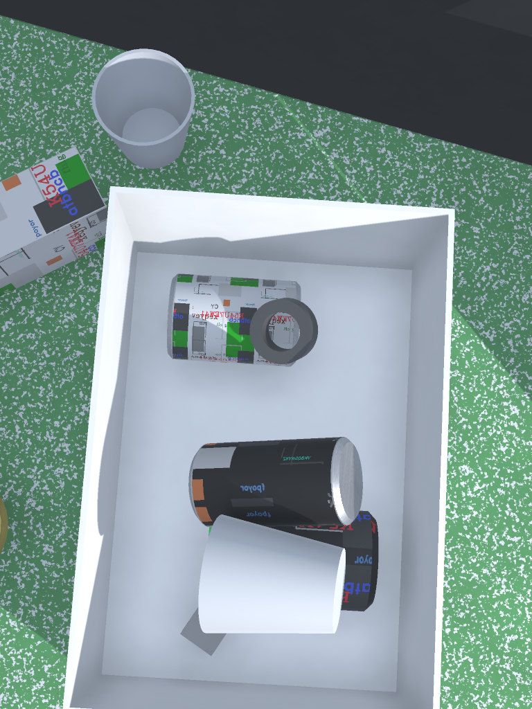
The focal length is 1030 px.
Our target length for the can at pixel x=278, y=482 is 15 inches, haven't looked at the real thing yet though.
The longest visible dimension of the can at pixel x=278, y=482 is 5.3 inches.
